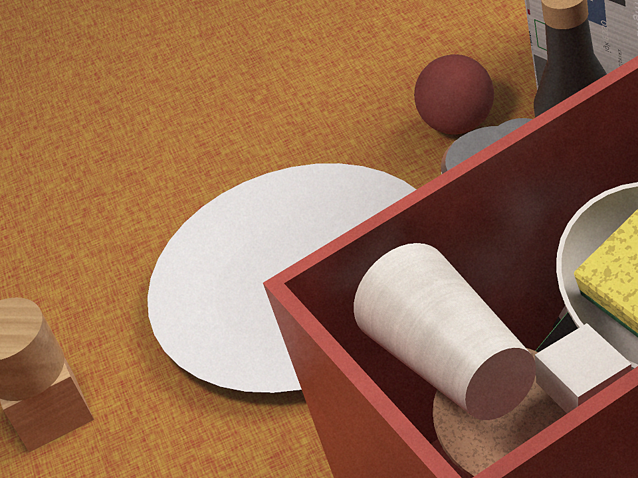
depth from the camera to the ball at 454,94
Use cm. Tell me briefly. Estimated at 115.4 centimetres.
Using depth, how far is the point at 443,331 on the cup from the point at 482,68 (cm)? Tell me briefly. roughly 45.7 centimetres
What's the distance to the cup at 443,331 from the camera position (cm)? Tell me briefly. Roughly 76.3 centimetres from the viewpoint.
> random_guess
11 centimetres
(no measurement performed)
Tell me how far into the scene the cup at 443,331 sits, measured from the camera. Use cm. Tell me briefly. Somewhere near 76.3 centimetres.
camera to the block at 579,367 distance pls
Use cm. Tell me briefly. 77.8 centimetres or so.
